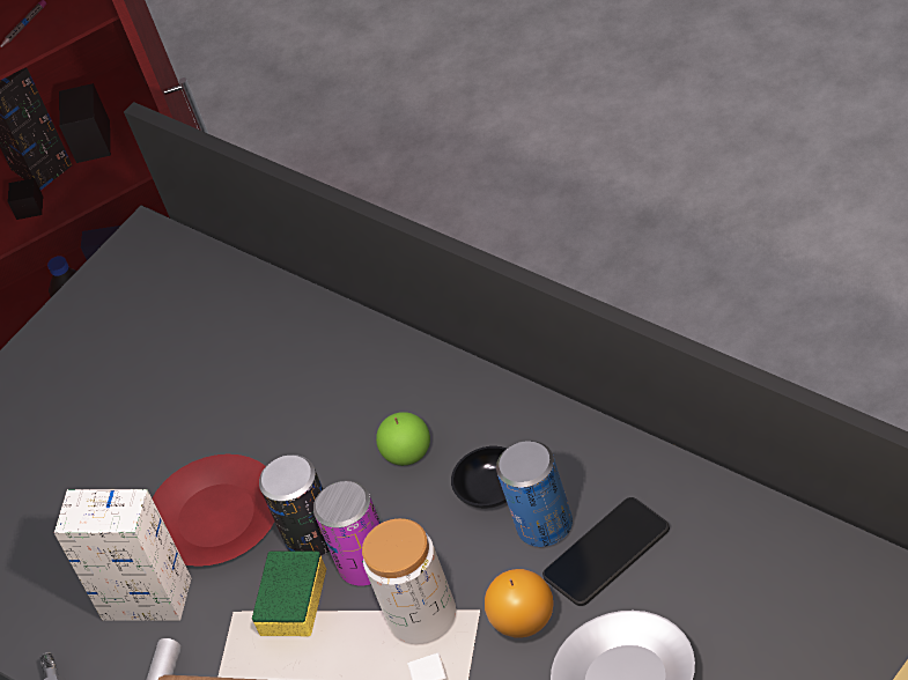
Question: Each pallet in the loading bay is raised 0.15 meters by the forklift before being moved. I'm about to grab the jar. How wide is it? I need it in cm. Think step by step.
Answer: Distance ≈ 312.4 cm
Edge pixels: (375, 594), (441, 567)
Size in the image = √((441 − 375)² + (594 − 567)²) = 71 px
Focal length ≈ 2830 px
Physical size = distance × size in the image / focal length = 312.4 × 71 / 2830 = 7.8 cm
